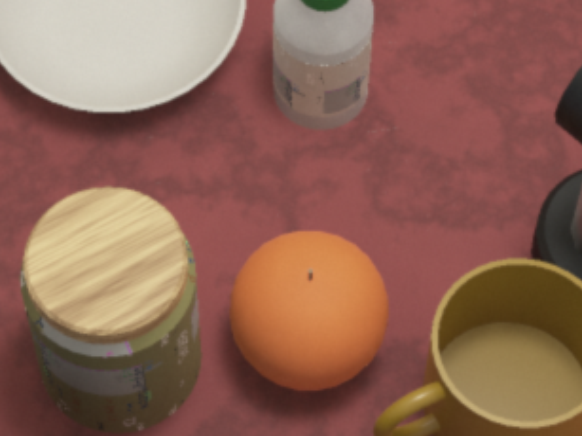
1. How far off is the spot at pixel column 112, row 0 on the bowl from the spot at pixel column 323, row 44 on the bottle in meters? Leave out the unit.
0.168
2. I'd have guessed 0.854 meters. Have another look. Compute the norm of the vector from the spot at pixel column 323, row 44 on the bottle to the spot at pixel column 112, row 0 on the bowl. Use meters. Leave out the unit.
0.168
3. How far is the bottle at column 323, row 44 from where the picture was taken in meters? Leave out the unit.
1.134
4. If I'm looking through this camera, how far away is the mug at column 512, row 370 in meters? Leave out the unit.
1.142
